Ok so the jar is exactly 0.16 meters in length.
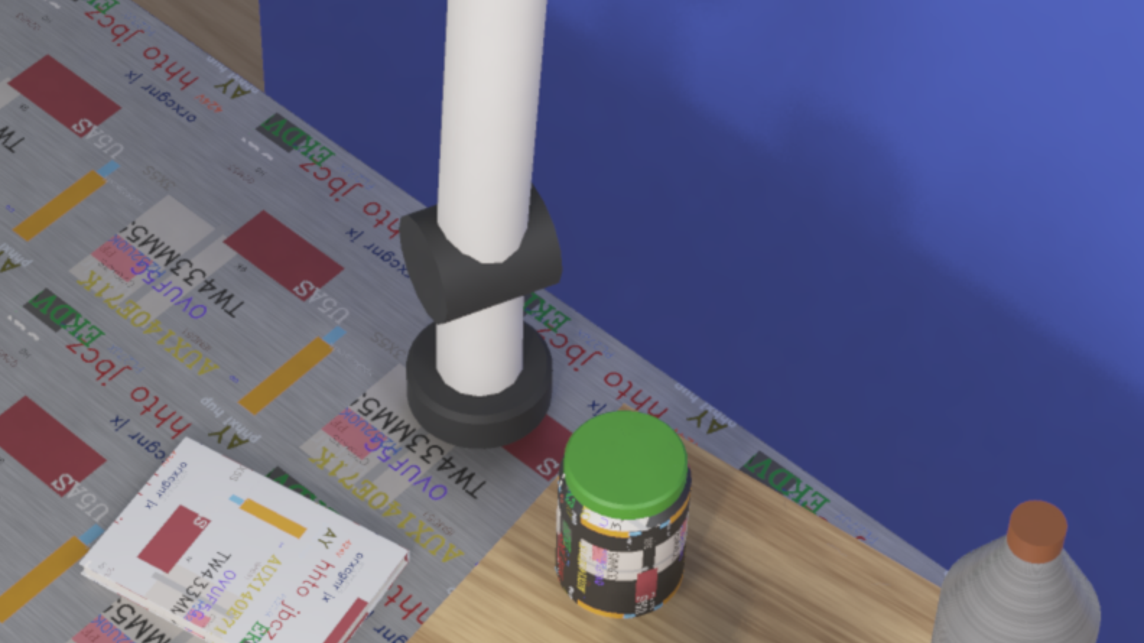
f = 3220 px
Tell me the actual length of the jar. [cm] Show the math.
True size = 16.0 cm (given)
No estimate is needed, so the answer is 16.0 cm.
